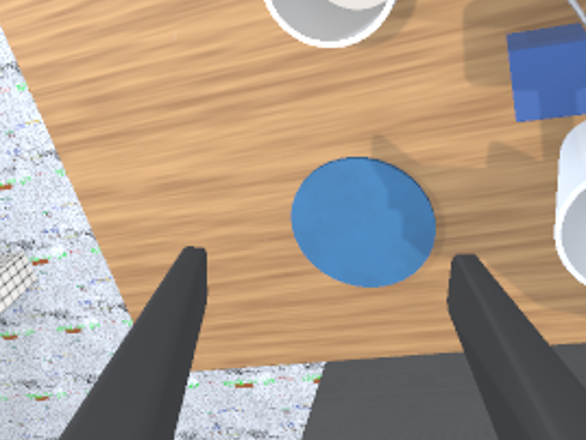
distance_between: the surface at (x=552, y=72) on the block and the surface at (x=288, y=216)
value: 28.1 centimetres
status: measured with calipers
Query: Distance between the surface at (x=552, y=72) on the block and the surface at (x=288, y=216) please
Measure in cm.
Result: 28.1 centimetres
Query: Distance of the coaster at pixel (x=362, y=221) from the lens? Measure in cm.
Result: 61.4 centimetres
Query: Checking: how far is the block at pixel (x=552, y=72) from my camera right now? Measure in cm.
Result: 45.7 centimetres
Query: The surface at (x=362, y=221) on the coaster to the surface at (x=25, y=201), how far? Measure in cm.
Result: 161 centimetres
